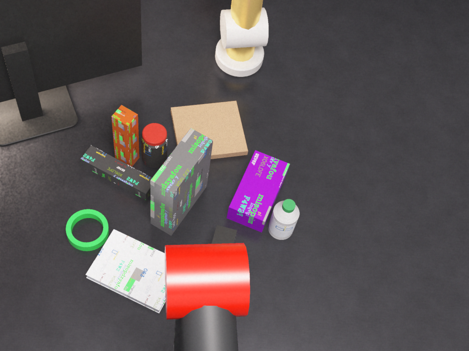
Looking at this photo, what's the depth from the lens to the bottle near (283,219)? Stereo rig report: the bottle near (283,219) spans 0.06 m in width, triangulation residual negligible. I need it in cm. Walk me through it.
True size: about 6.0 cm, as given
Edges: (271, 215), (296, 223)
Size in pixels = sqrt((296 - 271)^2 + (223 - 215)^2) = 26 px
Focal length: about 720 px
Distance = focal length * true size / size in pixels = 720 * 6.0 / 26 = 166.2 cm
